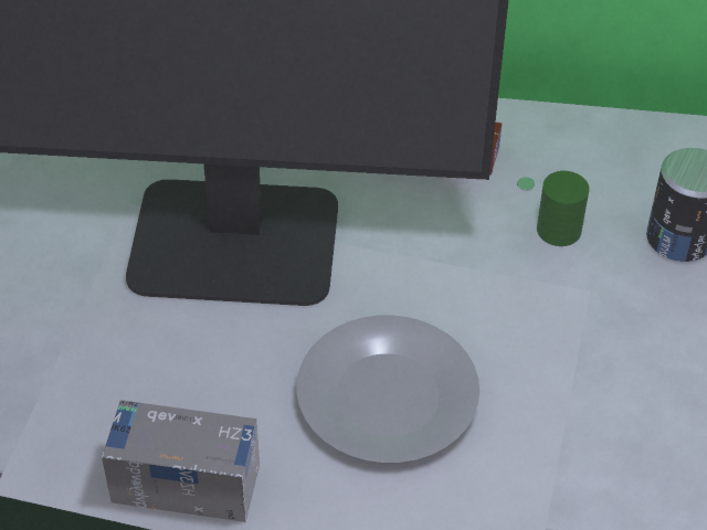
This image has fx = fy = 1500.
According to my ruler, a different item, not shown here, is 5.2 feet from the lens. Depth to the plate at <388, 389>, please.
about 5 feet
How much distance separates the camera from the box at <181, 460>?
about 4.5 feet
